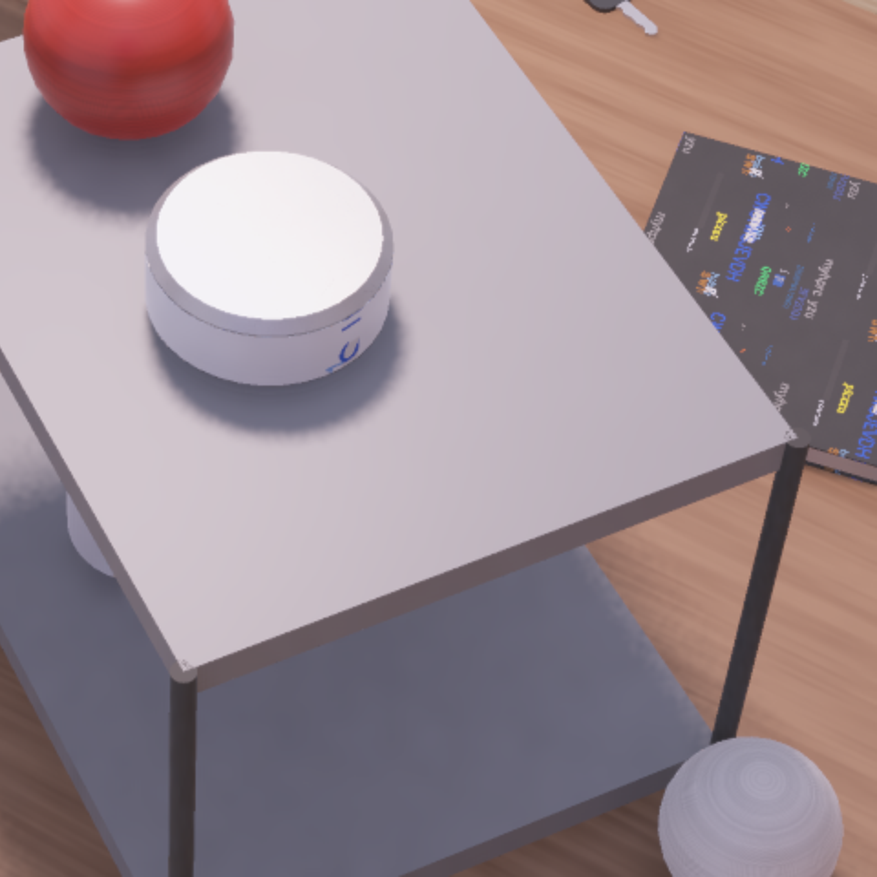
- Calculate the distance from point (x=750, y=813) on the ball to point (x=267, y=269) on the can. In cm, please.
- Around 26.9 centimetres.
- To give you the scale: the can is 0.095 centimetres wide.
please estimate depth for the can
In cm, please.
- Around 109.6 centimetres.
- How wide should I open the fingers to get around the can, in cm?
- It looks closer to 8.3 centimetres, so I'd double-check that 0.095 centimetres.
